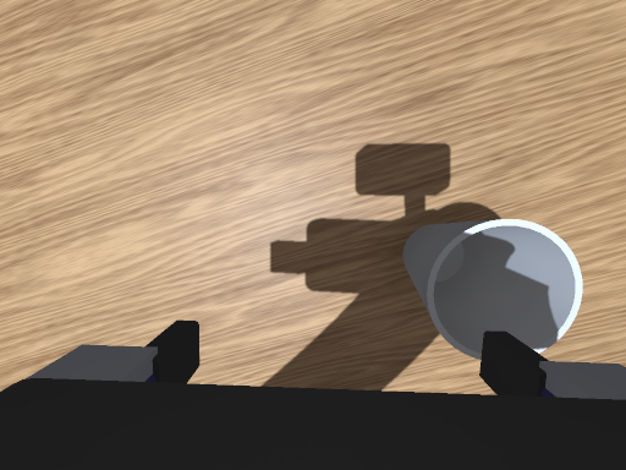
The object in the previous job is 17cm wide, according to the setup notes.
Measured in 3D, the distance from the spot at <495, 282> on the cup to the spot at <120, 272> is 28.4cm.
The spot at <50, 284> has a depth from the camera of 24.7cm.
